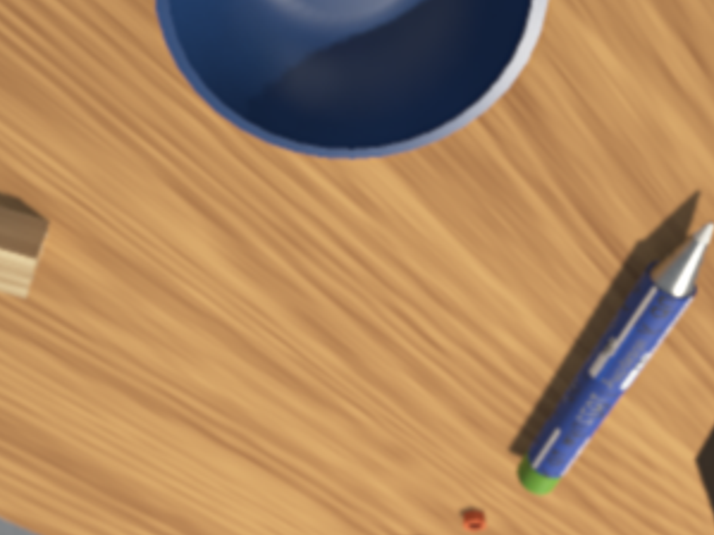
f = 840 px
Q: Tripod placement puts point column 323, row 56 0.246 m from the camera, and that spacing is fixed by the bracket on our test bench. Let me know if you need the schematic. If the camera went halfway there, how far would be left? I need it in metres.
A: 0.123
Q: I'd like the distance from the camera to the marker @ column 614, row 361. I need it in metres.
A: 0.34
